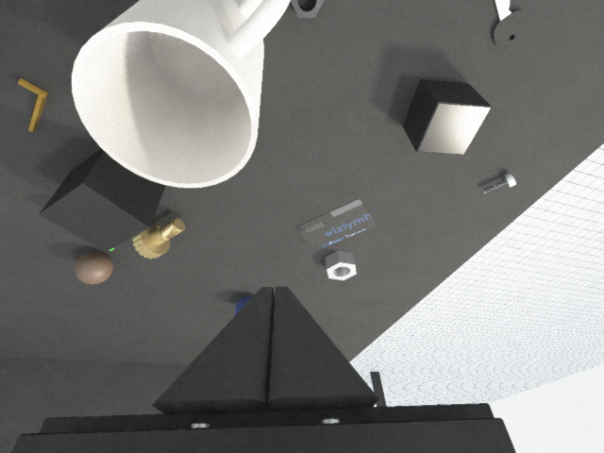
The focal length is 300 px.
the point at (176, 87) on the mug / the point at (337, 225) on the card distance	226 millimeters
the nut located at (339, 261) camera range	404 millimeters
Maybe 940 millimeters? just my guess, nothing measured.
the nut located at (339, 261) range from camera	404 millimeters
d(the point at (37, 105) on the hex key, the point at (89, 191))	83 millimeters
